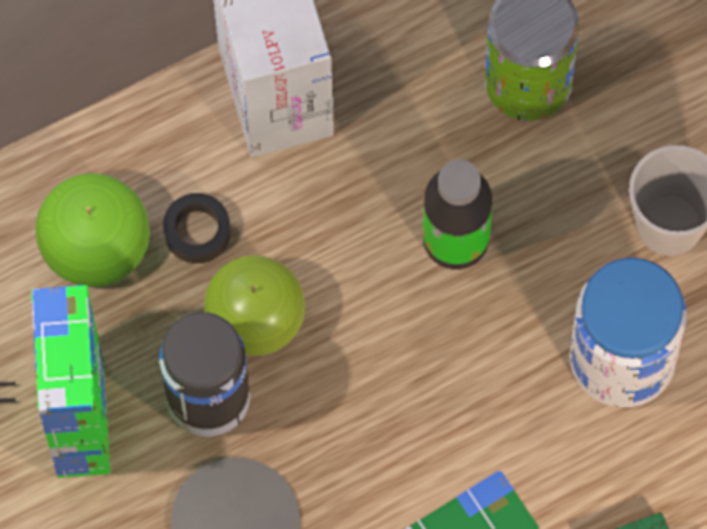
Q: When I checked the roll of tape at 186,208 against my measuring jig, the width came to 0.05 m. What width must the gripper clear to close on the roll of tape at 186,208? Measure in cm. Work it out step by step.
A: True span ≈ 5.0 cm (from the question)
There's nothing to calculate: the width is 5.0 cm.
